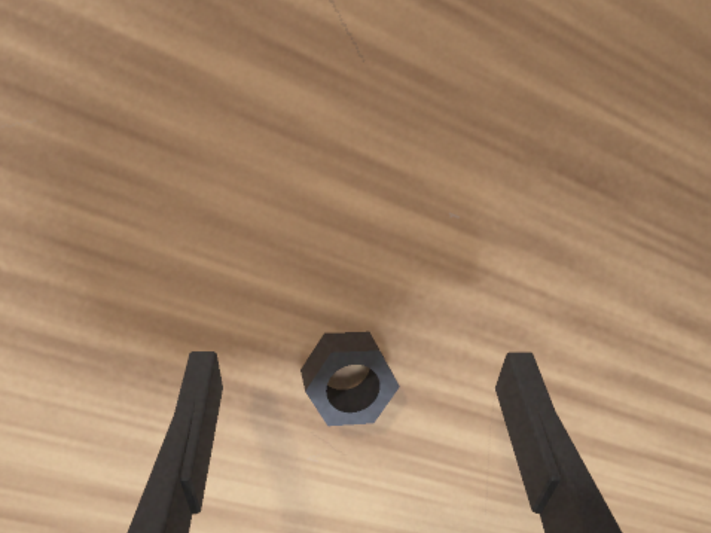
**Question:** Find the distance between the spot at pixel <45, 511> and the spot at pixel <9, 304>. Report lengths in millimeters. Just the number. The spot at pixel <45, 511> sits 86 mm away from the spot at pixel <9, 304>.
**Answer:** 86

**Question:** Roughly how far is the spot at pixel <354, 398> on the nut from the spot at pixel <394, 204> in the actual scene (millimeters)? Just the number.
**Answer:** 74

